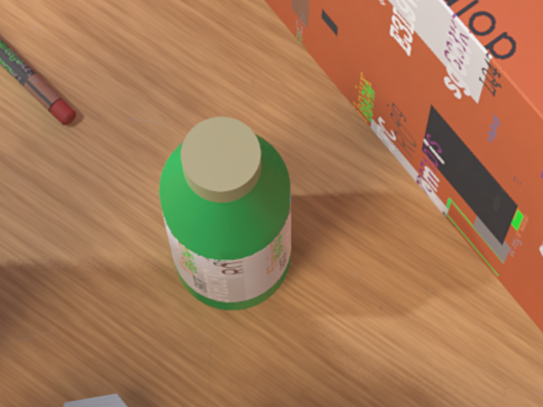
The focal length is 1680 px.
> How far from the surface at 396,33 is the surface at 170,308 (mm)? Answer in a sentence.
That's roughly 172 mm.
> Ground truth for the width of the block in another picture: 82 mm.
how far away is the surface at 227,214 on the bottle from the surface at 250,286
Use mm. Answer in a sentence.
I get 75 mm.
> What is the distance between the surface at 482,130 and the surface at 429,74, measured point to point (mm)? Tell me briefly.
About 32 mm apart.
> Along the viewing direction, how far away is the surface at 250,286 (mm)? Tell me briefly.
Close to 716 mm.
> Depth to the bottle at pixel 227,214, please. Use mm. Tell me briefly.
Maybe 648 mm.
